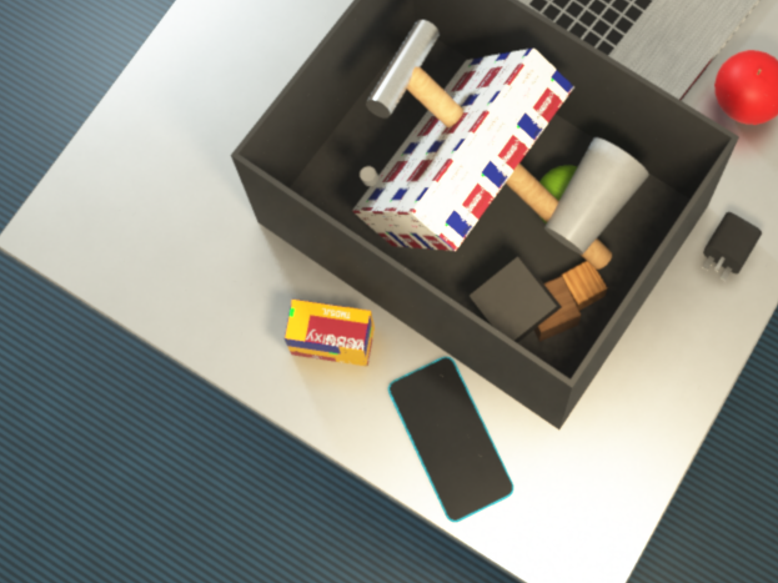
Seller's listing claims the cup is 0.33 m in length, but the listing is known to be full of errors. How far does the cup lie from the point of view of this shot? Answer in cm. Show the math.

Actual size: about 11.3 cm
Opposite edges: (563, 244), (624, 152)
Size in pixels = sqrt((624 - 563)^2 + (244 - 152)^2) = 110 px
Focal length: about 1580 px
Distance from the camera = focal length * actual size / size in pixels = 1580 * 11.3 / 110 = 162.3 cm
